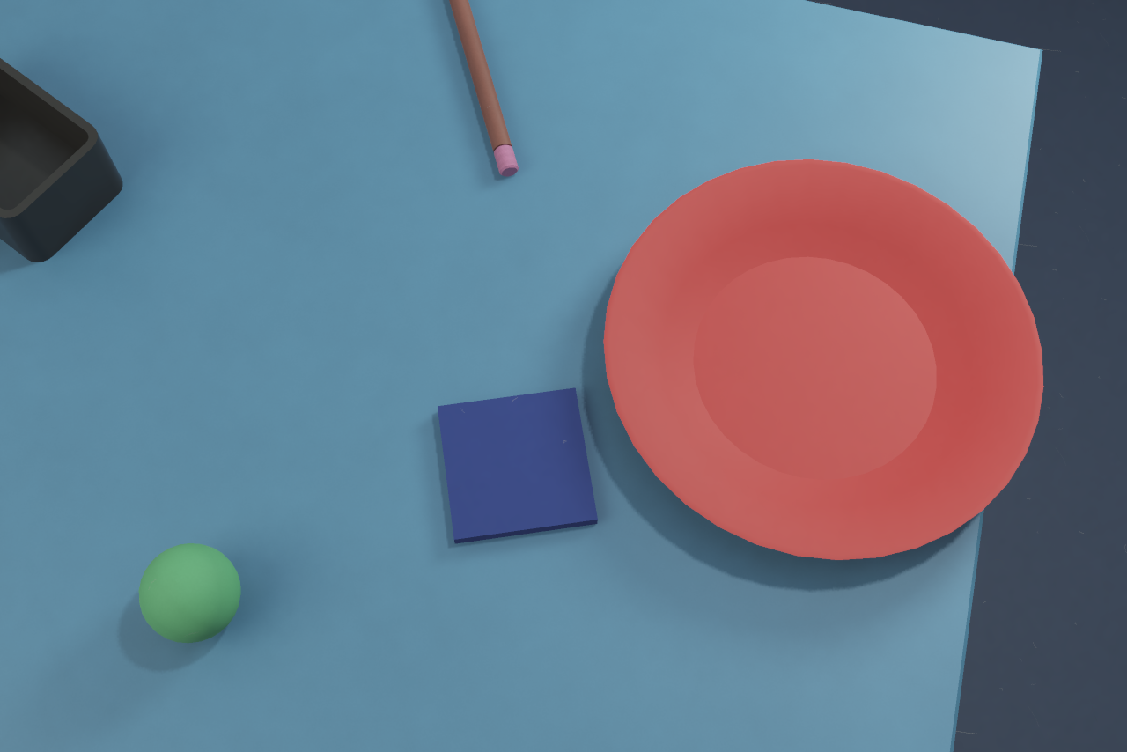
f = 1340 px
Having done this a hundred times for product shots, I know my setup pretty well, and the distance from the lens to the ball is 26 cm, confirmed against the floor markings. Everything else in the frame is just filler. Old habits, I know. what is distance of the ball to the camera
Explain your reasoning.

Distance from the camera ≈ 26.0 cm (as stated)
There's nothing to calculate: the depth is 26.0 cm.
